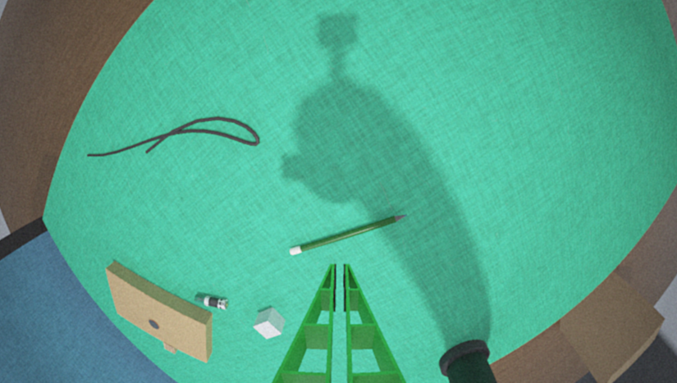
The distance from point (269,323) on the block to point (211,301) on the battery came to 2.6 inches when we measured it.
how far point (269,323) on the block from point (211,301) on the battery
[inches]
2.6

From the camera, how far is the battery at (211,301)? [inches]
8.6

